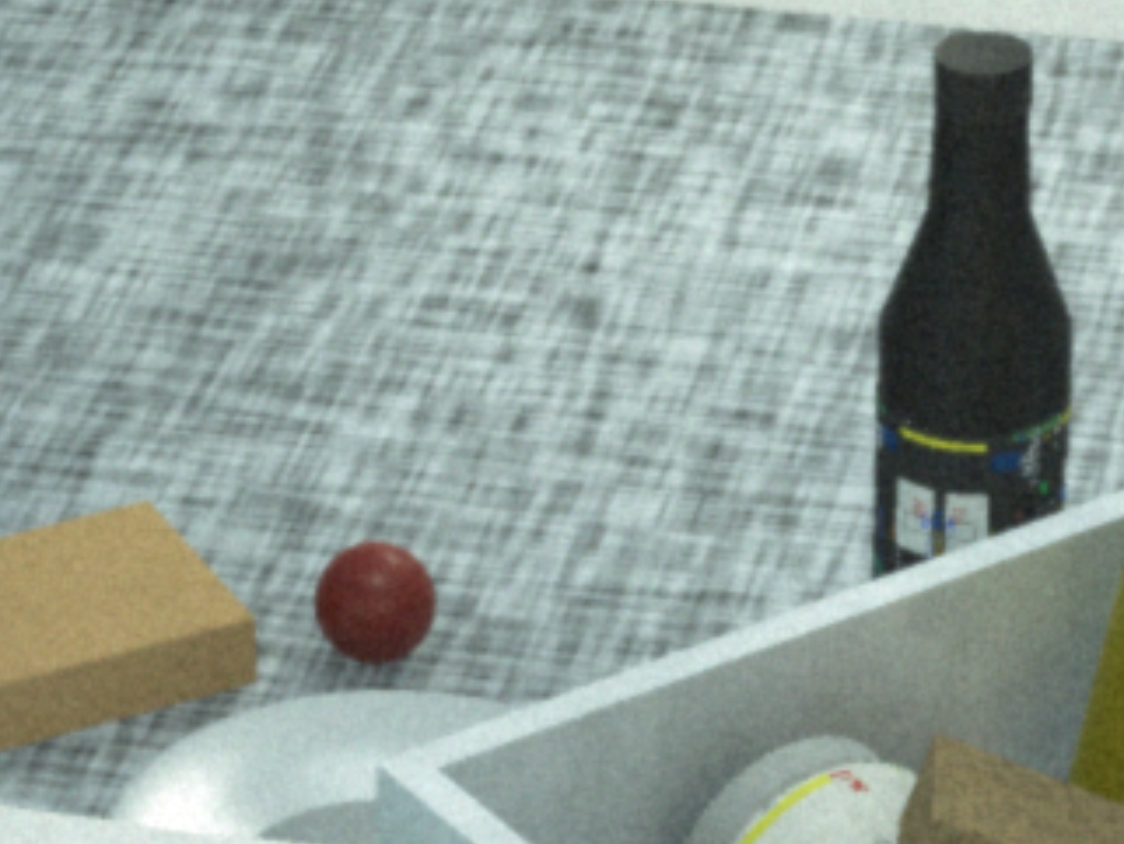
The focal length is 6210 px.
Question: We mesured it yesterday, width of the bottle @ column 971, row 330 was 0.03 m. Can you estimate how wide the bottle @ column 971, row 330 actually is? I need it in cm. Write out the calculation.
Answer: Physical size = 3.0 cm (from the question)
No estimate is needed, so the answer is 3.0 cm.
